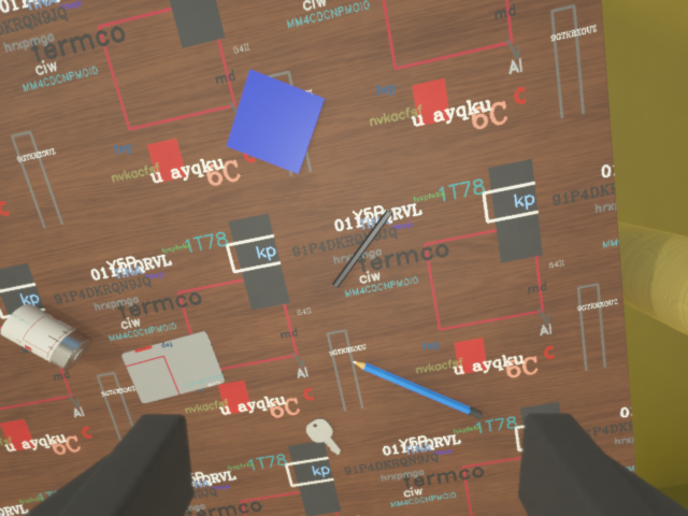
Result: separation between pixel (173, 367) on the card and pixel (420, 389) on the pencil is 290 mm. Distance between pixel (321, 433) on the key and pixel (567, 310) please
roughly 316 mm
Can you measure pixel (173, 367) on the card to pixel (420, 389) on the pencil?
290 mm
